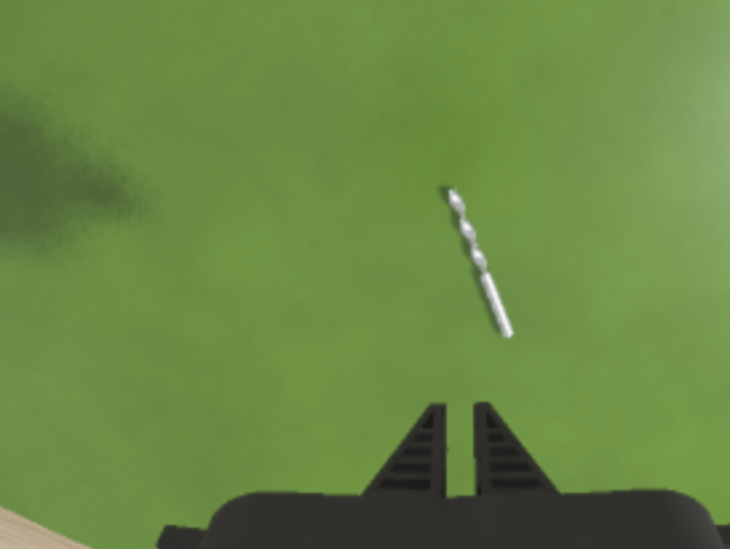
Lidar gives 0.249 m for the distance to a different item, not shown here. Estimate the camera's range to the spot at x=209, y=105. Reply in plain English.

Looks like 0.257 m.

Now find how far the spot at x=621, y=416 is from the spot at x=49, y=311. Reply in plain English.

About 0.251 m.

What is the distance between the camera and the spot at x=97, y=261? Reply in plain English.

Close to 0.284 m.

